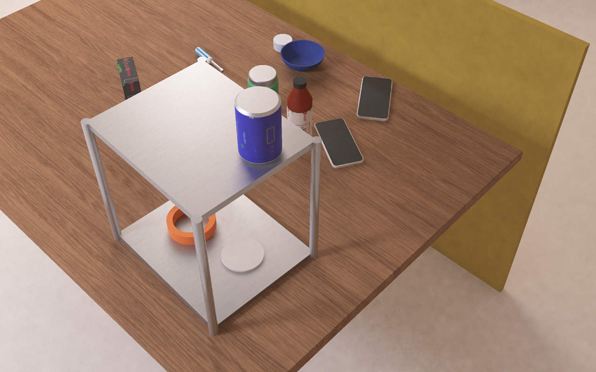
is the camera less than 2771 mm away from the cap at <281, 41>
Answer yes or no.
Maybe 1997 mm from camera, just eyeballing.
Yes
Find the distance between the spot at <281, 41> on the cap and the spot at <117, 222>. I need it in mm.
734 mm
